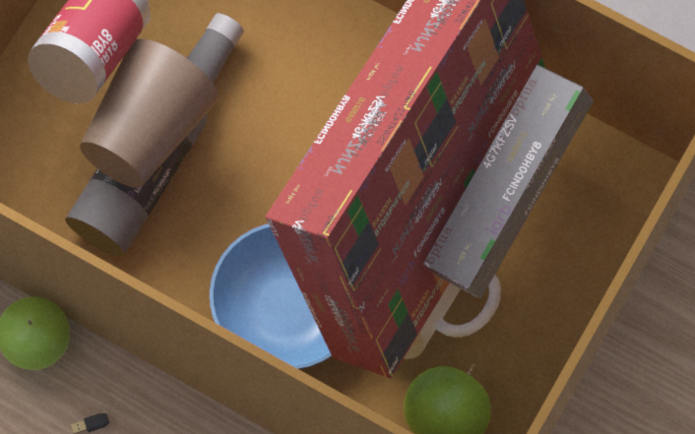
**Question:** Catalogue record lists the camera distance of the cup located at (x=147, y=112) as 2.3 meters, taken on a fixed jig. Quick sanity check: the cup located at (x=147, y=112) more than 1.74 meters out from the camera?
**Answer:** Yes.

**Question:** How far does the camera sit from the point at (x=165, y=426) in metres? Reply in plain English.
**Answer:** The camera is 2.37 meters from the point at (x=165, y=426).

